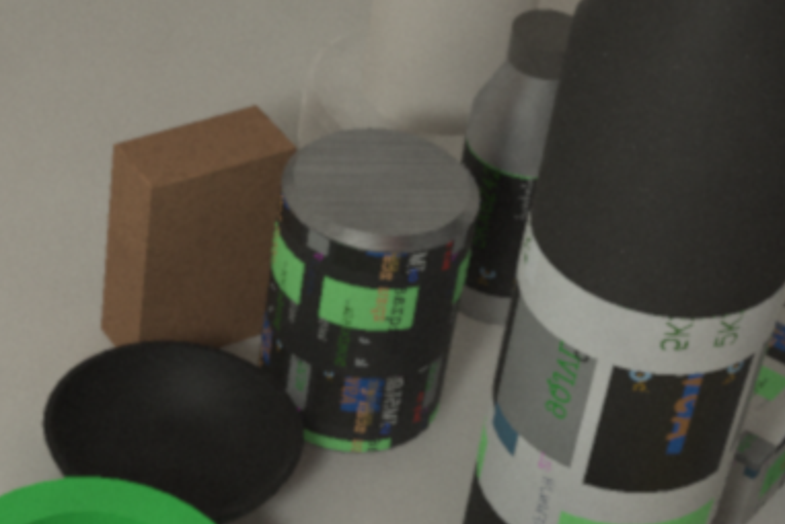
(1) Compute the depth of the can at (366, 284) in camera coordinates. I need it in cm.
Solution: 89.8 centimetres.
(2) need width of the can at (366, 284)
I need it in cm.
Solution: 7.1 centimetres.
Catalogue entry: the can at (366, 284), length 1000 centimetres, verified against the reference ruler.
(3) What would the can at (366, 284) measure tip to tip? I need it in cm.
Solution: It looks closer to 12.6 centimetres, so I'd double-check that 1000 centimetres.
